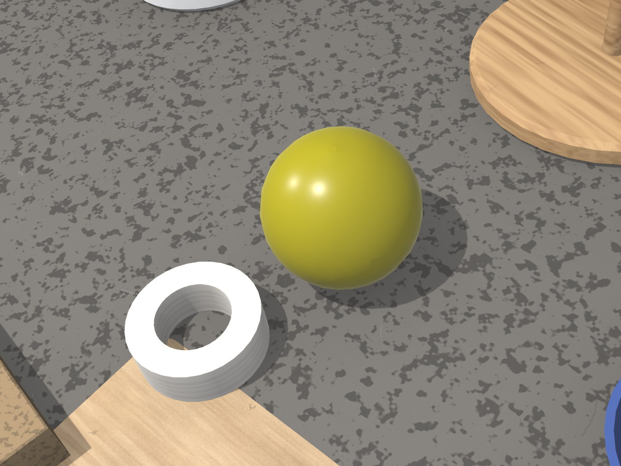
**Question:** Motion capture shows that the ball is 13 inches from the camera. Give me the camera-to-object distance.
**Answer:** 13 inches.

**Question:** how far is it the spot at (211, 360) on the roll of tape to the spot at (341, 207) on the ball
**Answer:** Approx. 3 inches.

